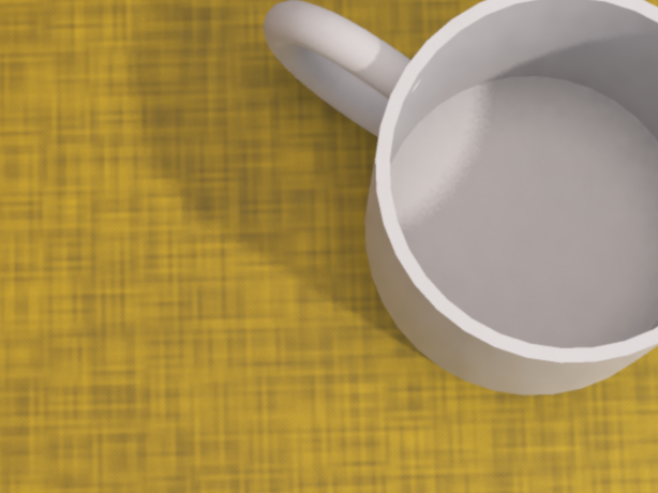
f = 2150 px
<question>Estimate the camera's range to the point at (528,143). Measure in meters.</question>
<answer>0.533m</answer>
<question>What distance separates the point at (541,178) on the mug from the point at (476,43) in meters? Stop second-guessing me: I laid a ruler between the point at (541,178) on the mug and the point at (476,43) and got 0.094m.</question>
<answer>0.094m</answer>
